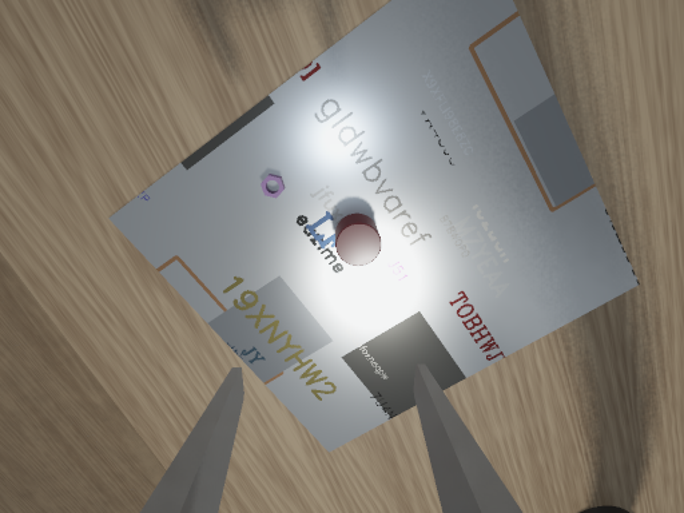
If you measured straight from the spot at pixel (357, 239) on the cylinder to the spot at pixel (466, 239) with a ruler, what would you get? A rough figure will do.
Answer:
About 10 cm.
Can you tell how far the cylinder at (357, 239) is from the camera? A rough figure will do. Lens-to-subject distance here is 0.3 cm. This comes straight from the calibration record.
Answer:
It looks closer to 30 cm, so I'd double-check that 0.3 cm.
